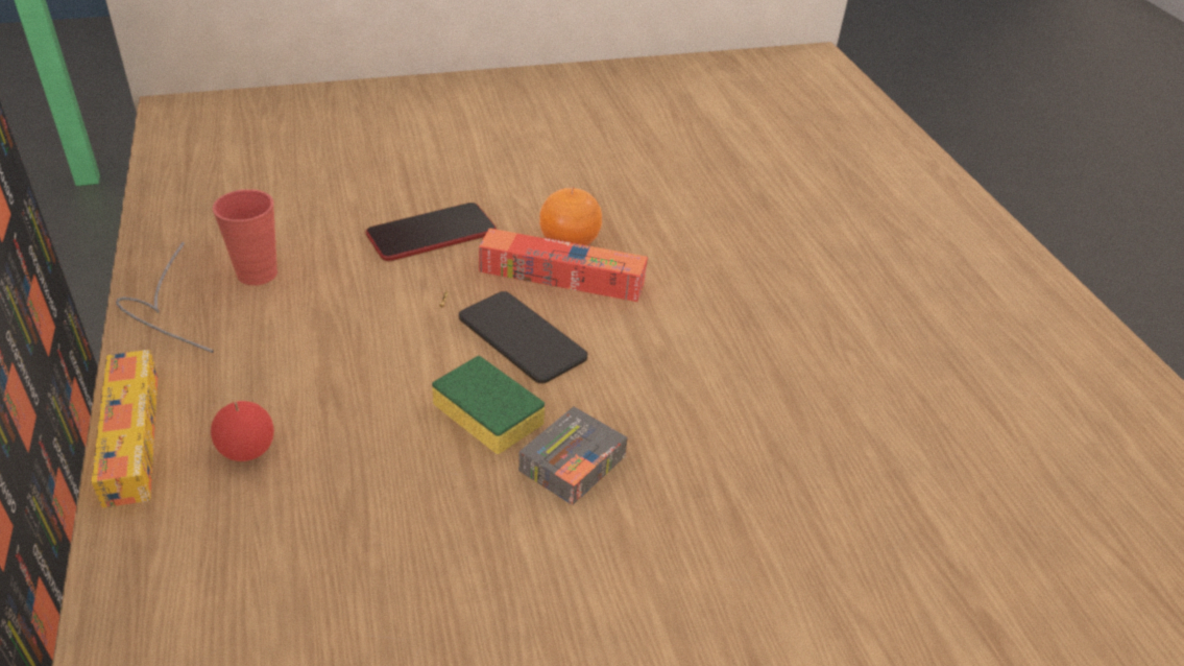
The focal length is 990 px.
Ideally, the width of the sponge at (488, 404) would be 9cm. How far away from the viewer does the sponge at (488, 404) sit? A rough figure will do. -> 100cm
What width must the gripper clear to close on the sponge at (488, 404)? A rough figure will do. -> 7cm
